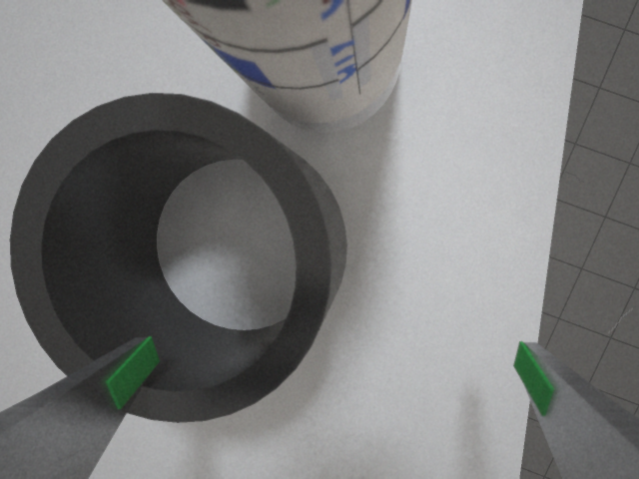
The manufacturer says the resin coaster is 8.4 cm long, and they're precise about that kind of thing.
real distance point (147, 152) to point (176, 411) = 8.2 cm
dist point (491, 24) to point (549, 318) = 12.3 cm
